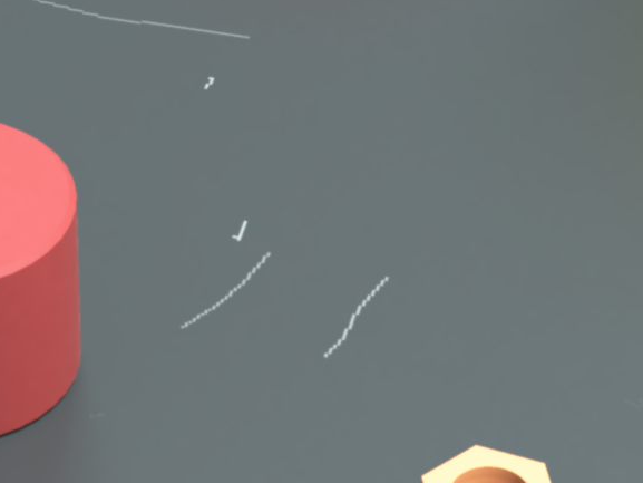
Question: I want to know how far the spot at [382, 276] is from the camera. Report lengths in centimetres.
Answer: 52.3 centimeters

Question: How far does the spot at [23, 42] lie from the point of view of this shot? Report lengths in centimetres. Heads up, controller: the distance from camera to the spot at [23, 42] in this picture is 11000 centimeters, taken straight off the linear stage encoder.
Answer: I think there's been a mix-up: it looks like 56.3 centimeters, not 11000 centimeters.

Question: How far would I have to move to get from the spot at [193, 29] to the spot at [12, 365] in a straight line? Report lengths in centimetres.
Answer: 9.3 centimeters

